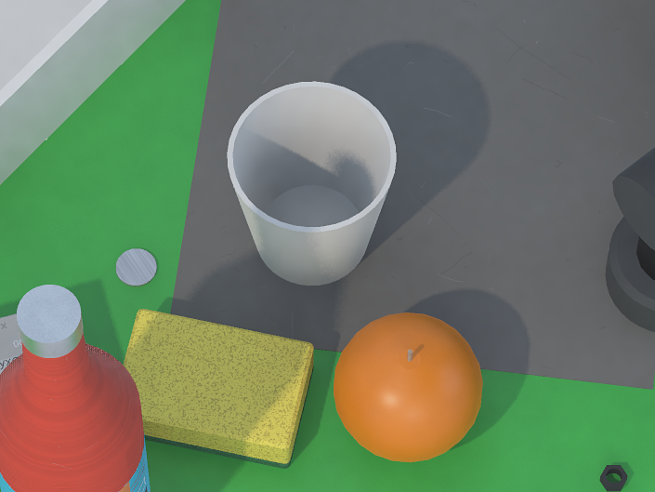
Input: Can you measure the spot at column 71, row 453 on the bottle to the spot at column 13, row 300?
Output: Around 0.27 metres.
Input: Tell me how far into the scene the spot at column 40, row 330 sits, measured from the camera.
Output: Close to 1.68 metres.
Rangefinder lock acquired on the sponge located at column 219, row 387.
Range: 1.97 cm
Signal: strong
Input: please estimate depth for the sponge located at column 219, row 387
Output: I think there's been a mix-up: it looks like 1.97 metres, not 1.97 cm.
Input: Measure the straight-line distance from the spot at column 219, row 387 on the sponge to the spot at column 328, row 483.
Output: The distance is about 0.08 metres.
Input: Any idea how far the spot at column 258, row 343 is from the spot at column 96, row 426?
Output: 0.23 metres or so.
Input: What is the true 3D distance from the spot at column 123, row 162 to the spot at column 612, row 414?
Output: 0.31 metres
